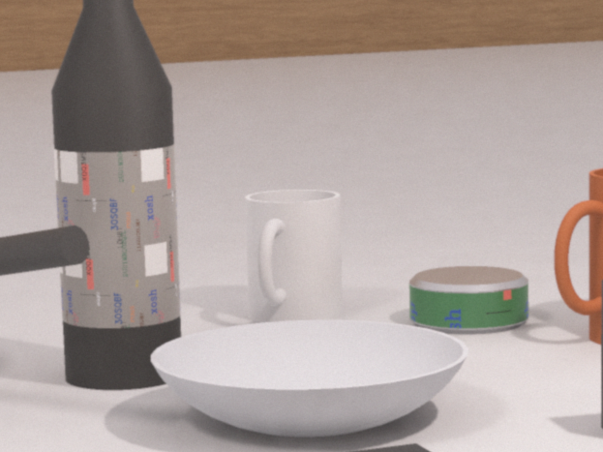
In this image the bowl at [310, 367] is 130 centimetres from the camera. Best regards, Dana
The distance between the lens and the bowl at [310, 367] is 130 centimetres.
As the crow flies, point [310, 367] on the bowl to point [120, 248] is 15.5 centimetres.
